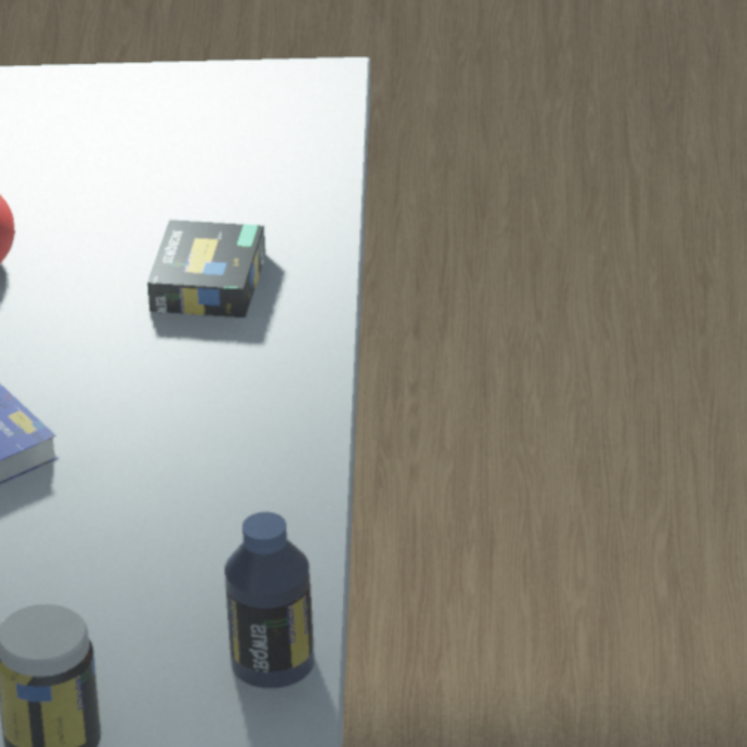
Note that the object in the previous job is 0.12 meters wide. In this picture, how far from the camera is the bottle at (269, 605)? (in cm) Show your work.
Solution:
Physical span ≈ 5.7 cm
Edges: (226, 603), (310, 597)
Span in pixels = √((310 − 226)² + (603 − 597)²) = 84 px
Focal length ≈ 5050 px
Depth = focal length × physical span ÷ span in pixels = 5050 × 5.7 ÷ 84 = 342.7 cm
